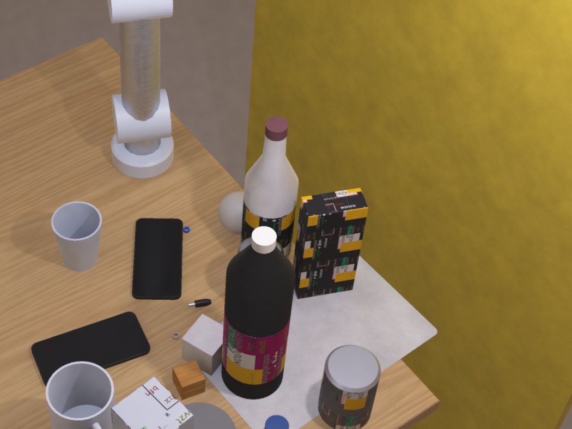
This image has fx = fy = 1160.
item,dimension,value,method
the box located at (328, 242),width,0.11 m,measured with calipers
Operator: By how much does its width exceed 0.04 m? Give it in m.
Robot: It works out to 0.07 m.
